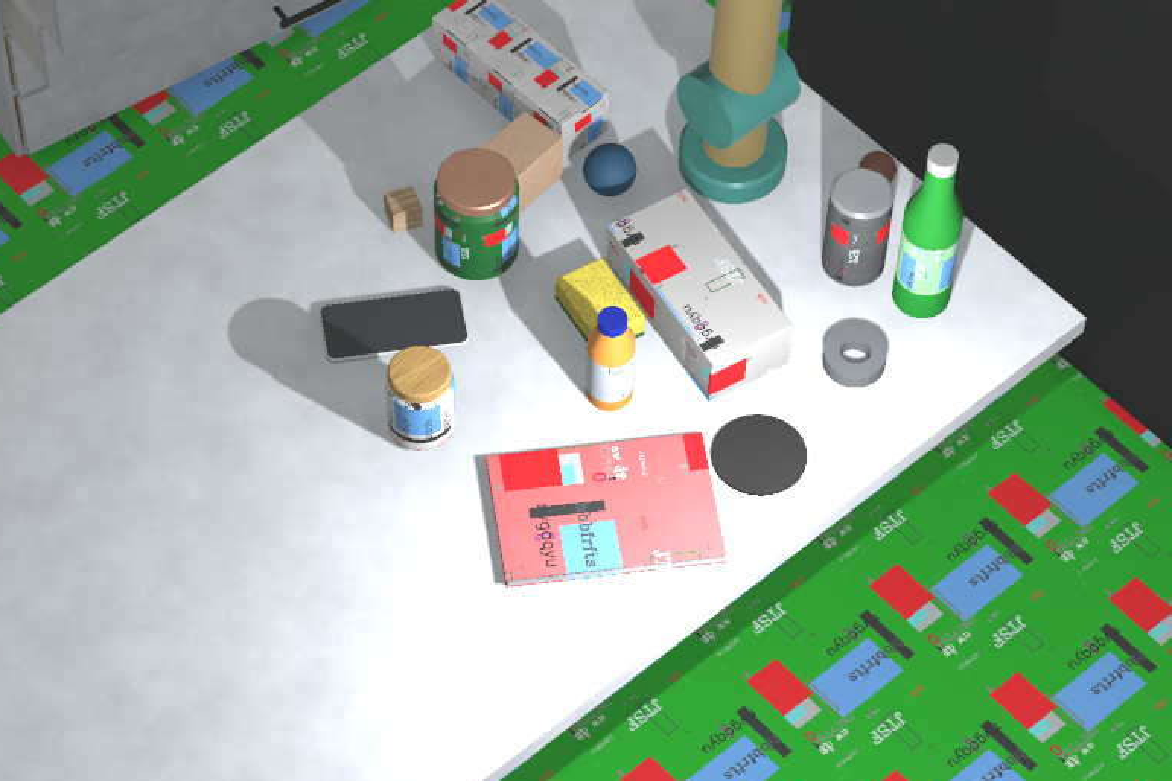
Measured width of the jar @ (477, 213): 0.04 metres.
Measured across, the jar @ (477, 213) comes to 0.04 metres.
